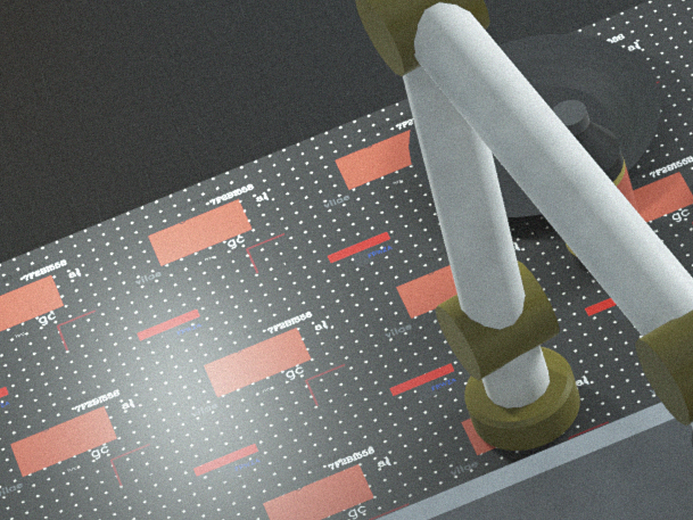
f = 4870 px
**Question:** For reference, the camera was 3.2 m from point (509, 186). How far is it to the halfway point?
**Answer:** 1.6 m.

